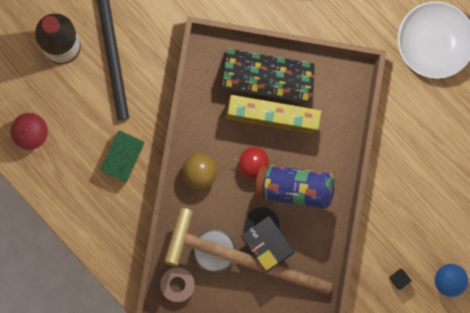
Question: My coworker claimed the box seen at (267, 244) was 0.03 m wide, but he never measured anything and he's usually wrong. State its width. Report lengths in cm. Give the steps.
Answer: Distance ≈ 267.7 cm
Edges: (254, 254), (281, 234)
Size in pixels = √((281 - 254)² + (254 - 234)²) = 34 px
Focal length ≈ 1370 px
Actual size = distance · size in pixels / focal length = 267.7 · 34 / 1370 = 6.6 cm
